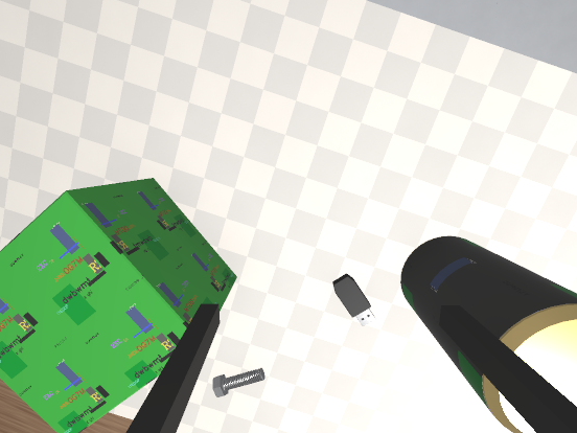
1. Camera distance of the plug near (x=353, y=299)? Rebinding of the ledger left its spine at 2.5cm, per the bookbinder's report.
24.6cm
